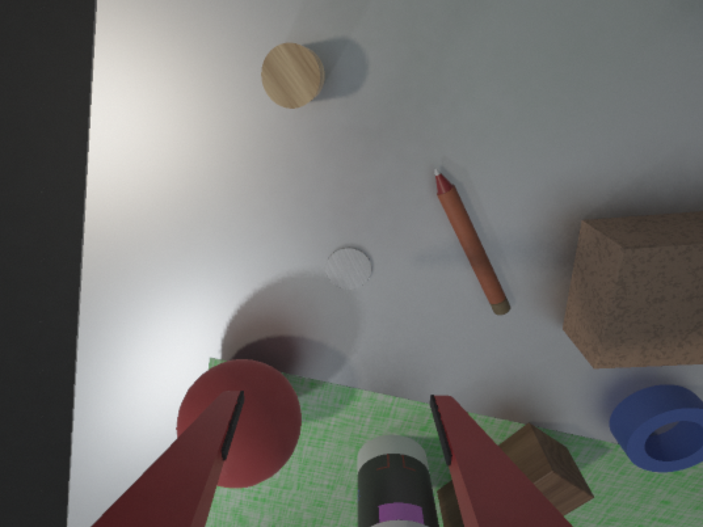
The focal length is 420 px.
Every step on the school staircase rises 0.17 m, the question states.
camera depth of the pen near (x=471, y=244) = 0.21 m
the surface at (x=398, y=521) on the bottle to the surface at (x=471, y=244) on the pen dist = 0.15 m
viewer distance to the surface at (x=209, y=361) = 0.25 m
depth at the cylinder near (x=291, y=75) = 0.16 m
